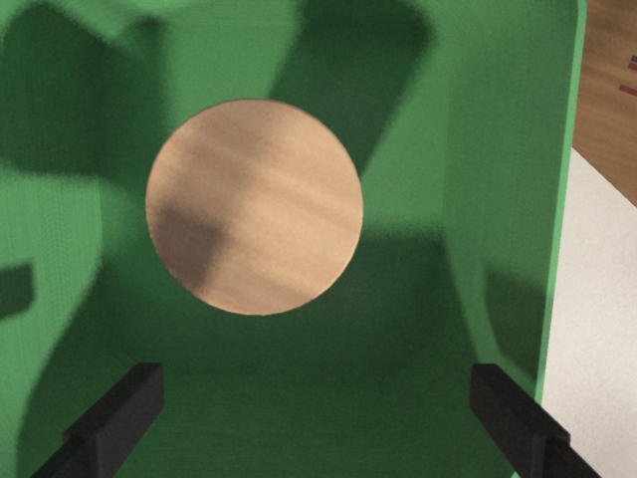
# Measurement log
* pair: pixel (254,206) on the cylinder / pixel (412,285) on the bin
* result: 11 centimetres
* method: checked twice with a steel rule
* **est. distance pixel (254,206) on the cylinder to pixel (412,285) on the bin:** 11 centimetres
